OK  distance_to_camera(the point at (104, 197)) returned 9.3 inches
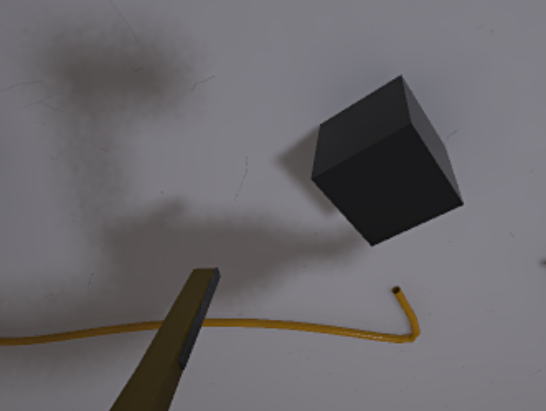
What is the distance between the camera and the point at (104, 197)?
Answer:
9.3 inches from the camera.
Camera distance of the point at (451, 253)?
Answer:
8.6 inches from the camera.
